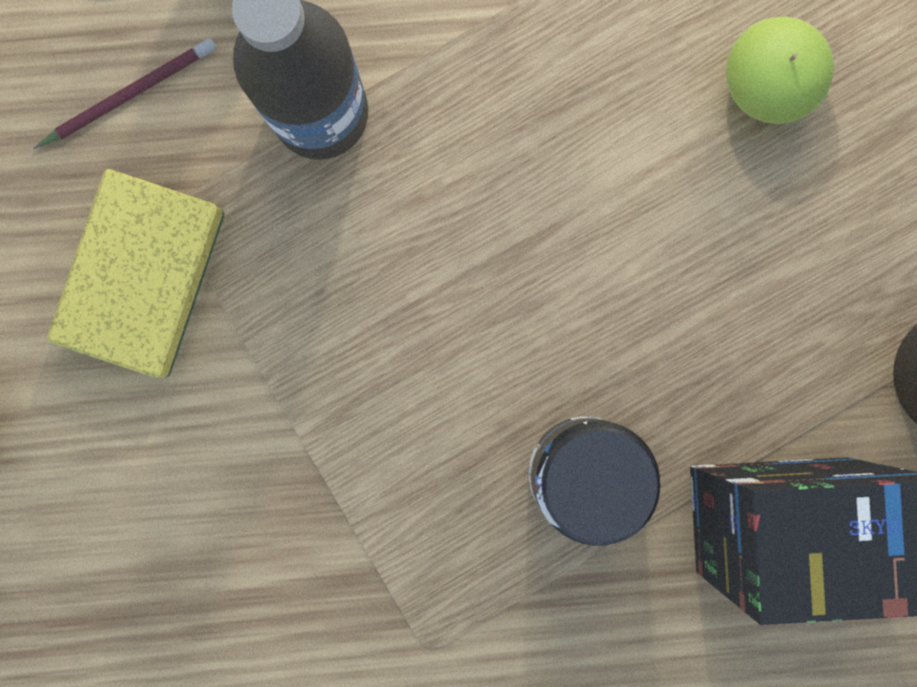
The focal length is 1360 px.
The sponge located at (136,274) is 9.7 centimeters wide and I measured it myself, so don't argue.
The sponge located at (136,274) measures 9.7 centimeters across.
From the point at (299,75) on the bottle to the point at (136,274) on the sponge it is 26.3 centimeters.
